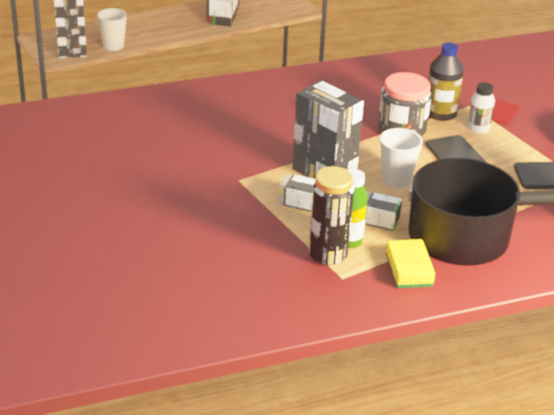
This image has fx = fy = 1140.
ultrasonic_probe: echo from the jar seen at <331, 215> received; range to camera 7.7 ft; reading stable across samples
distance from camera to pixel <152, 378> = 7 ft
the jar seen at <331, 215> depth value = 7.7 ft
